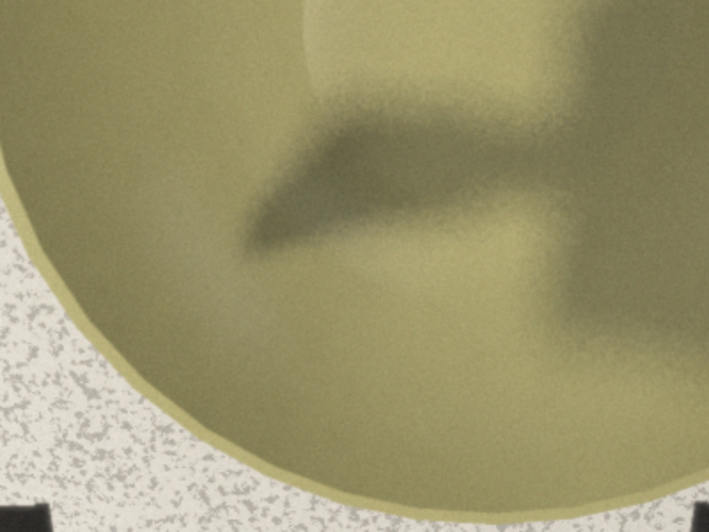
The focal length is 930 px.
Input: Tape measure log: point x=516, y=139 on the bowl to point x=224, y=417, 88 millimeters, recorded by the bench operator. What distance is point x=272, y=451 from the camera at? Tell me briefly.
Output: The depth is 189 millimeters.
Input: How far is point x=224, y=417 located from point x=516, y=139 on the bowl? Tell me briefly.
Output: It comes to 88 millimeters.
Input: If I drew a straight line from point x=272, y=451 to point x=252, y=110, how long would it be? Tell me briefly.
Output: 73 millimeters
